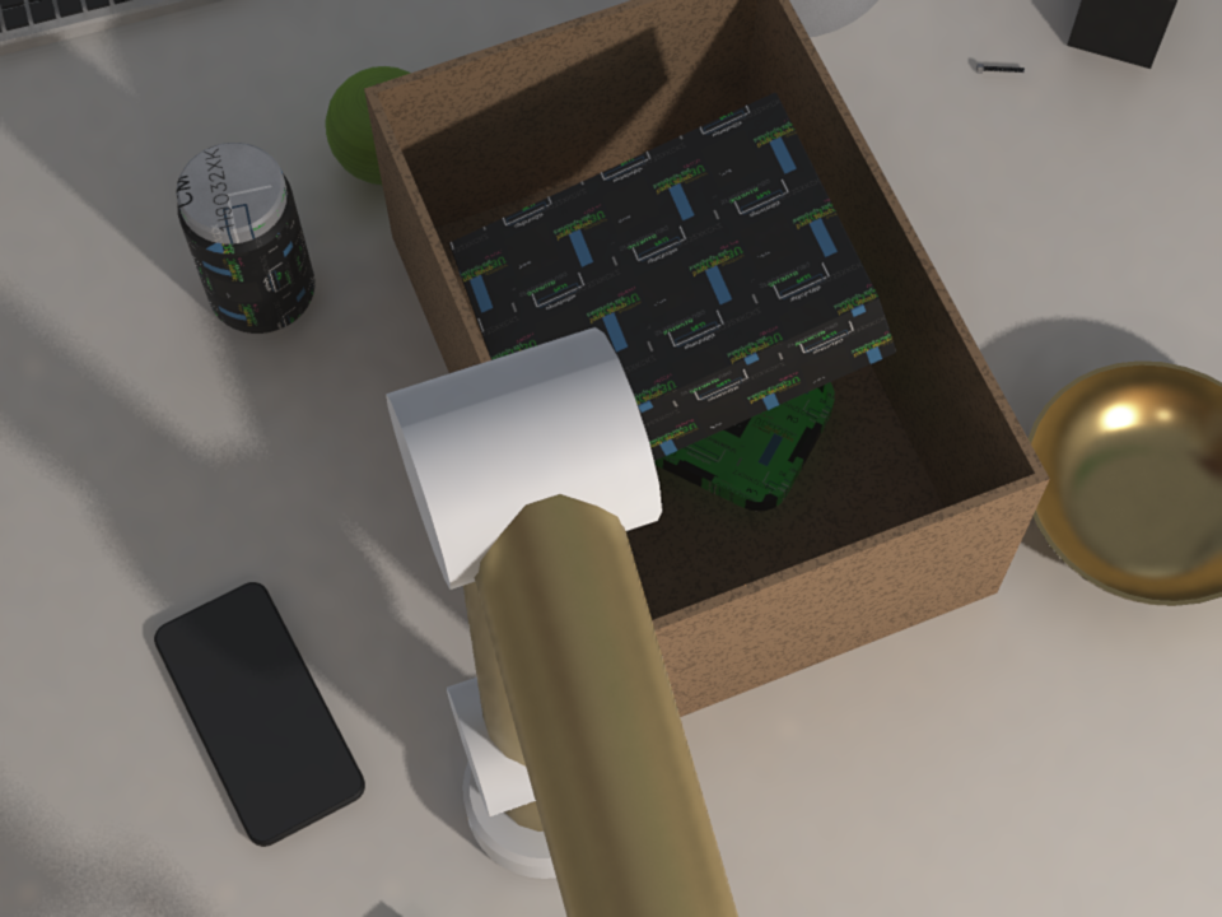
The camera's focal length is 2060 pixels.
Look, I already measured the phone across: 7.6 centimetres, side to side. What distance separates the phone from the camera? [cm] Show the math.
True size: about 7.6 cm (given)
Edges: (202, 742), (315, 685)
Size in the image = sqrt((315 - 202)^2 + (742 - 685)^2) = 127 px
Distance = focal length * true size / size in the image = 2060 * 7.6 / 127 = 123.3 cm
